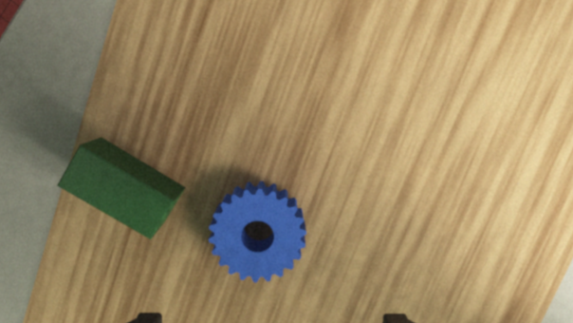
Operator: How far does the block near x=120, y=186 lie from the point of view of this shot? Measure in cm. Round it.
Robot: 23 cm
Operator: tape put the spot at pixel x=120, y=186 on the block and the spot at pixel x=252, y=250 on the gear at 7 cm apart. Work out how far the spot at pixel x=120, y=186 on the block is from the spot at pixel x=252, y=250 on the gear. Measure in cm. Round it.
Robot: 7 cm
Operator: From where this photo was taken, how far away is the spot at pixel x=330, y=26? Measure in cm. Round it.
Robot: 24 cm
